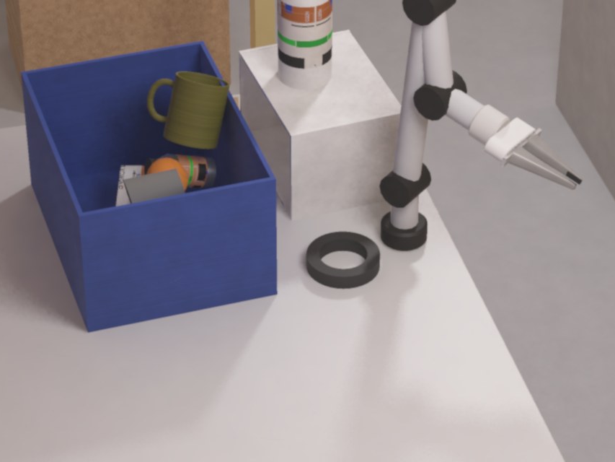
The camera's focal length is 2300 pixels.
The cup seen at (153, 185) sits 3.5 meters from the camera.
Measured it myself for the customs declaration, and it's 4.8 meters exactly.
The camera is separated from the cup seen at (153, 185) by 4.8 meters.
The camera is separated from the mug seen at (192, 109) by 4.9 meters.
